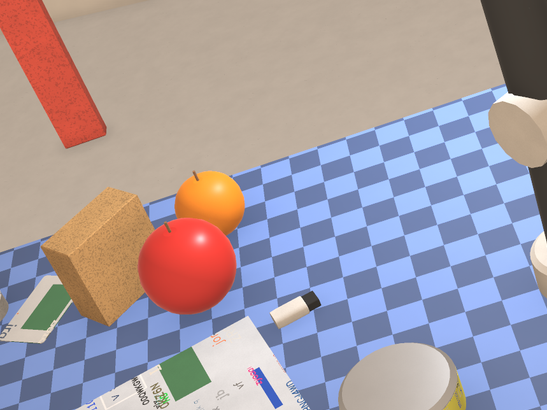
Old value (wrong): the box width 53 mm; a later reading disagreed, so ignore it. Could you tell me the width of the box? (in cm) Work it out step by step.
Distance from the camera ≈ 103.0 cm
Edges: (68, 292), (150, 219)
Size in pixels = √((150 − 68)² + (292 − 219)²) = 110 px
Focal length ≈ 1190 px
Actual size = distance from the camera × size in pixels ÷ focal length = 103.0 × 110 ÷ 1190 = 9.5 cm
